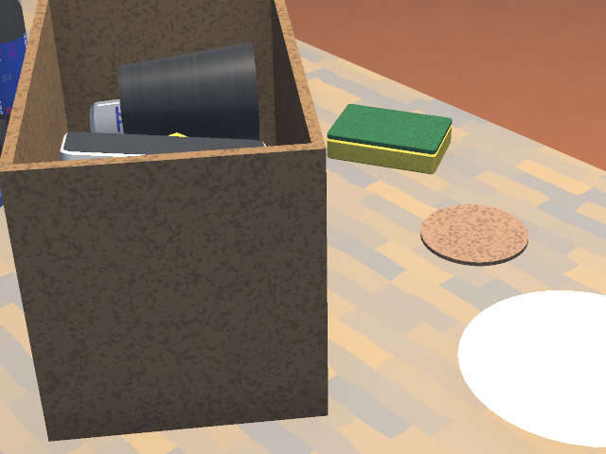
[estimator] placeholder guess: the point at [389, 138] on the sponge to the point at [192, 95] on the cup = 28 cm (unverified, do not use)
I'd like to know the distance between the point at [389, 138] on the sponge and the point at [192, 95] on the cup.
Around 32.5 cm.
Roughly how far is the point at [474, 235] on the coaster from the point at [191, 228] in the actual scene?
I get 36.7 cm.
